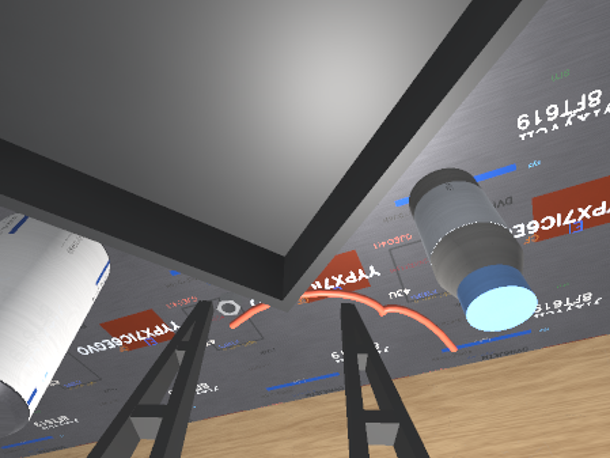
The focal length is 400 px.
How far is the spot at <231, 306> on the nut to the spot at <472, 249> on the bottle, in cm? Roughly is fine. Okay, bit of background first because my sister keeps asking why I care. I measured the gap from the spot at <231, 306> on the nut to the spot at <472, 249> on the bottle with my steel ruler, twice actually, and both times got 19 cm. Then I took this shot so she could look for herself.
19 cm.
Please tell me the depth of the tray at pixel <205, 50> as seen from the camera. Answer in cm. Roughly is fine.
Roughly 19 cm.
